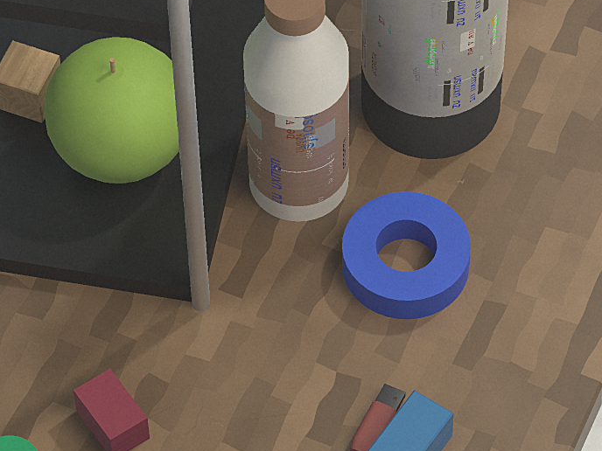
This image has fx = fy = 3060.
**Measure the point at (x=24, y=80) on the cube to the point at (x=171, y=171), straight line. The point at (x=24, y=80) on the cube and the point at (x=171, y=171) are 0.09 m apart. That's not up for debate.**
0.09 m

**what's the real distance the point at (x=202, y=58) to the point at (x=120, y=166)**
0.11 m

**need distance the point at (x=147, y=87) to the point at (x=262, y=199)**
0.09 m

